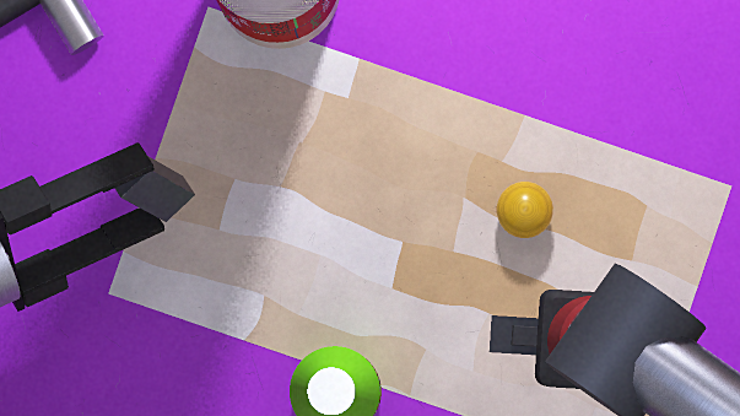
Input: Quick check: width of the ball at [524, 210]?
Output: Roughly 0.04 m
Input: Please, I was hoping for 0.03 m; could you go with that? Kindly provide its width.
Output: Roughly 0.04 m
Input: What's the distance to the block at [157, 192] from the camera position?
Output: Roughly 2.16 m
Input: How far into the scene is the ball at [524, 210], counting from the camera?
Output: Roughly 2.22 m
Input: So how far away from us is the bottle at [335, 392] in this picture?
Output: Roughly 2.02 m
